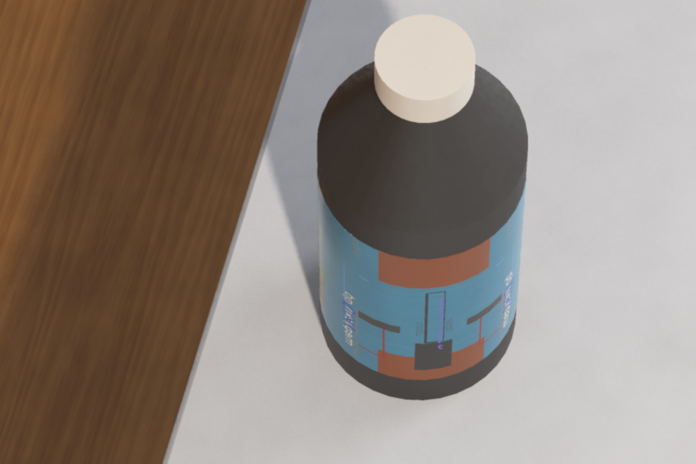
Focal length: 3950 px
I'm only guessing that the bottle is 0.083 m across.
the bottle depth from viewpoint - 1.195 m
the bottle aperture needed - 0.064 m
